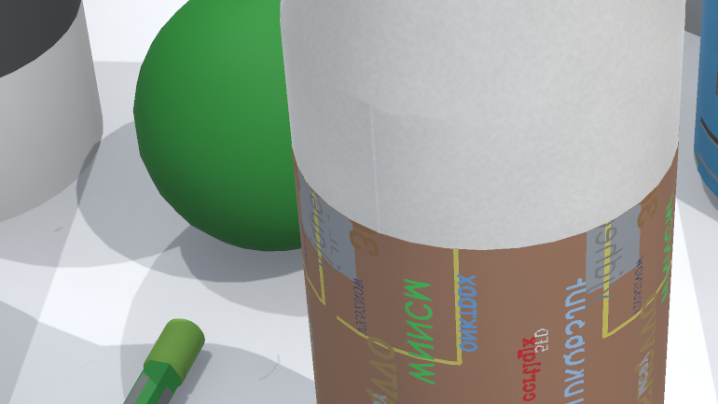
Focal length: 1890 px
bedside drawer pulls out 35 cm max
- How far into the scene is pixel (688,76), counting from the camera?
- The camera is 50 cm from pixel (688,76).
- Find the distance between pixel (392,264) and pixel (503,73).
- The distance is about 3.8 cm.
